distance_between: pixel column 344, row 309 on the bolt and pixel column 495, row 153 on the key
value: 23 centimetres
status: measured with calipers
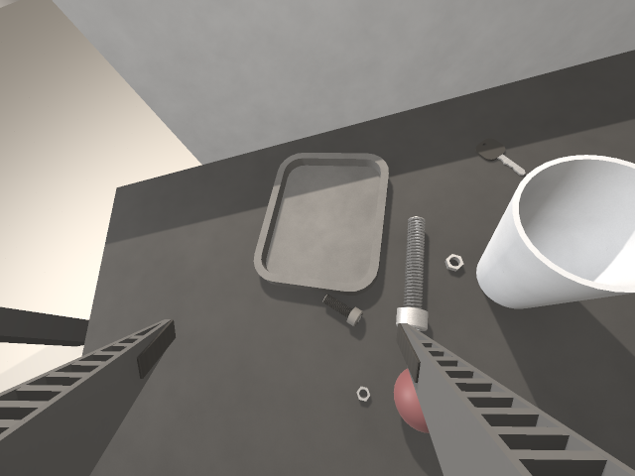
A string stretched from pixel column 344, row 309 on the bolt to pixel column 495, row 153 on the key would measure 23 centimetres.
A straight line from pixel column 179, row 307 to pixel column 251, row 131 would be 44.6 centimetres long.
